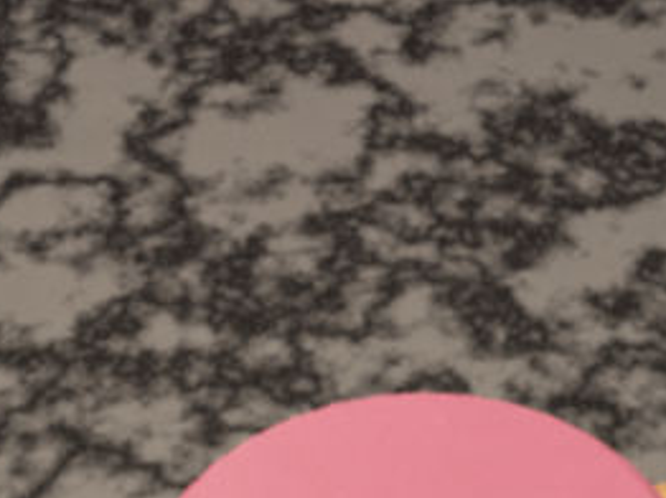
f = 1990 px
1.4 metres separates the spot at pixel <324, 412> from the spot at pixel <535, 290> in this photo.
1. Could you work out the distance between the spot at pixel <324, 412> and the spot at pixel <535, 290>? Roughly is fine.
1.4 metres.
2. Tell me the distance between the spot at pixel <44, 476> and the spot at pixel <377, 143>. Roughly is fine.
0.48 metres.
